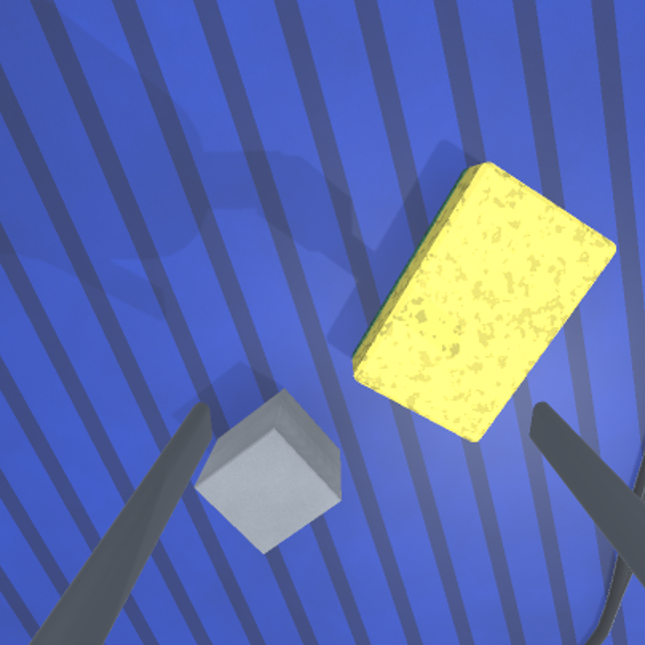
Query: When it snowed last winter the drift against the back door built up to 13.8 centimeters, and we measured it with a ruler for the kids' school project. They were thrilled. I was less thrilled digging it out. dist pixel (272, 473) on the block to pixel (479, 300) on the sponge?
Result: around 10.1 centimeters
